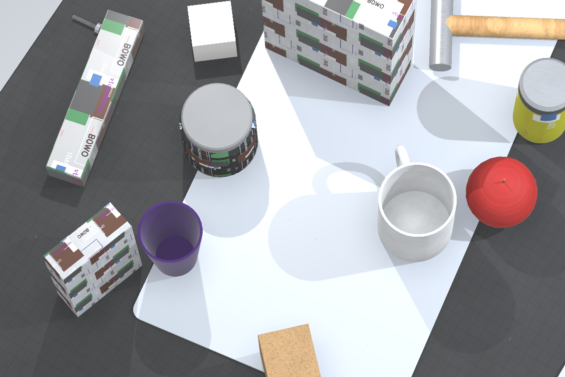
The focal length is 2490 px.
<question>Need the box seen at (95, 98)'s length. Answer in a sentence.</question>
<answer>Along its longest axis, the box seen at (95, 98) measures 0.22 m.</answer>
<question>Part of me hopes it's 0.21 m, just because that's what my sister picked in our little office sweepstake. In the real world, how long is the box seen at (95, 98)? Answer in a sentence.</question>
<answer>The true length of the box seen at (95, 98), not its pixel size, is 0.22 m.</answer>
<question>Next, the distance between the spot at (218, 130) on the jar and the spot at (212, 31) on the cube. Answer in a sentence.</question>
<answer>Going straight from the spot at (218, 130) on the jar to the spot at (212, 31) on the cube covers 0.15 m.</answer>
